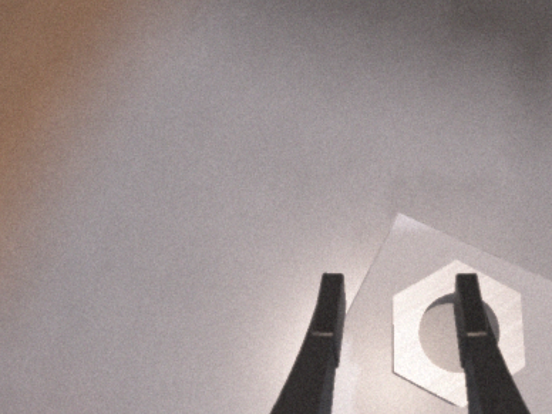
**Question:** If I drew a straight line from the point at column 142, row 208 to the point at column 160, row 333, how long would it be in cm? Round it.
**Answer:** They're about 6 centimetres apart.

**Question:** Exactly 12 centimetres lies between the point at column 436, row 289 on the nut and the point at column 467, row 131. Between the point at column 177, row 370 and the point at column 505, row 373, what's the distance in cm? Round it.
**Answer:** Straight line: 16 centimetres.

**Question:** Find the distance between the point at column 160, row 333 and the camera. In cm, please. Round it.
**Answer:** 23 centimetres.

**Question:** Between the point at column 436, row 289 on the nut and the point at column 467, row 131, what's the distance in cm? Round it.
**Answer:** 12 centimetres, as you mentioned.

